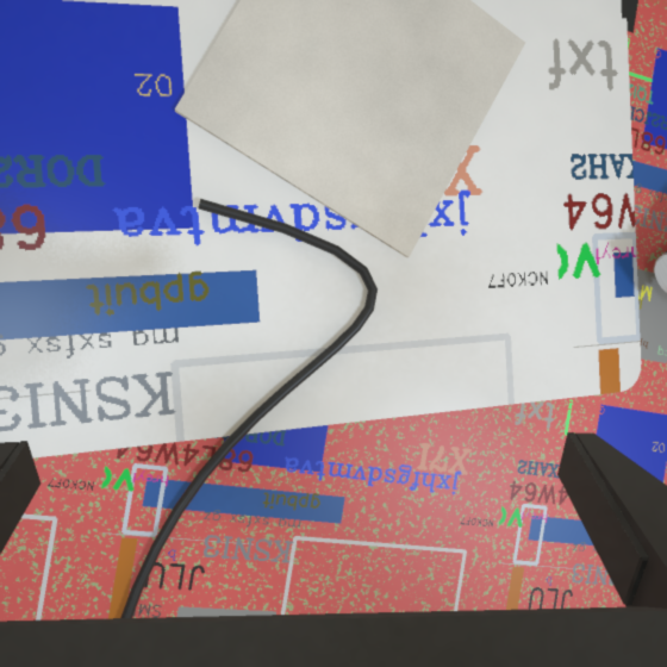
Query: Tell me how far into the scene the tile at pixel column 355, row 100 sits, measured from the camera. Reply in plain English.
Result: Around 23cm.
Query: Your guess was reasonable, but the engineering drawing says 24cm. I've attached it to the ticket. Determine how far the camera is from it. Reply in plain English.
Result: The stated value is 24cm.
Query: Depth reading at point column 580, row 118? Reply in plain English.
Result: 26.7cm.
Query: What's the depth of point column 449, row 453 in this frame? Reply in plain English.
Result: 25.7cm from the camera.
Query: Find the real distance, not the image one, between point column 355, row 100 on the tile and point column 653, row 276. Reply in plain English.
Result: 16cm
